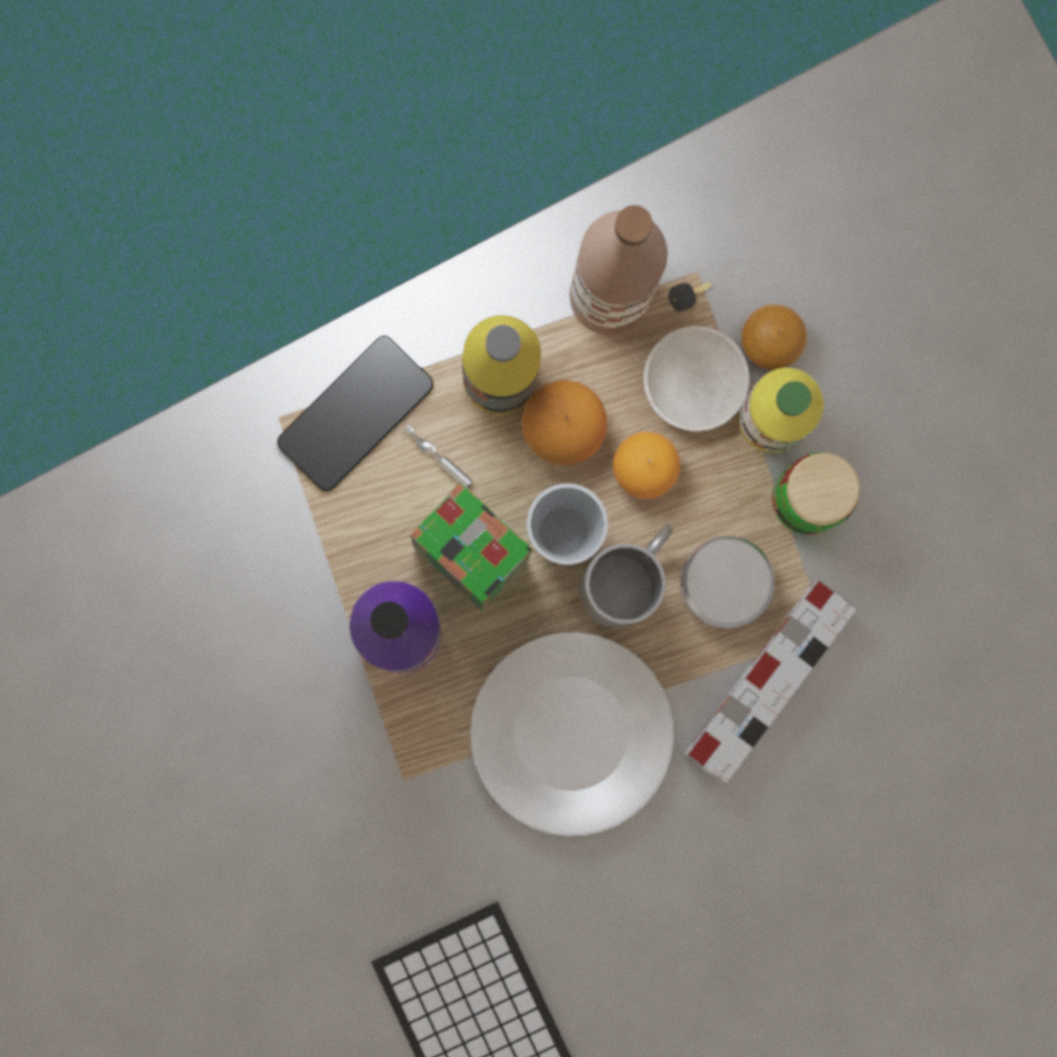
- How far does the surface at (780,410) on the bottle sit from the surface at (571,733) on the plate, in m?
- 0.36 metres
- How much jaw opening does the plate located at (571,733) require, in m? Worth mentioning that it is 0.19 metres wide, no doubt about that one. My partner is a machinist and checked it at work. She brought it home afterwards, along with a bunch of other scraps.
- 0.19 metres
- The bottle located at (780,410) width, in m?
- 0.06 metres
